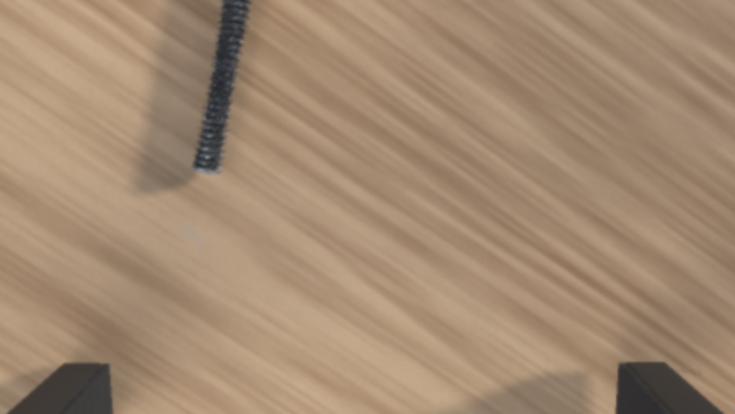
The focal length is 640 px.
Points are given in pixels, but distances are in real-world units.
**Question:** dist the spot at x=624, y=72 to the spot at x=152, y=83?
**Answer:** 7.8 cm.

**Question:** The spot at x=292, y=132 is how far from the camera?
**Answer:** 10.5 cm.

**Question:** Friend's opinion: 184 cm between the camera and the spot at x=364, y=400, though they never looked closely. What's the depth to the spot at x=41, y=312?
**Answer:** 10.8 cm.

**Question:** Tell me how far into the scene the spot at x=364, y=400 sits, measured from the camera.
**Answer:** 11.2 cm.

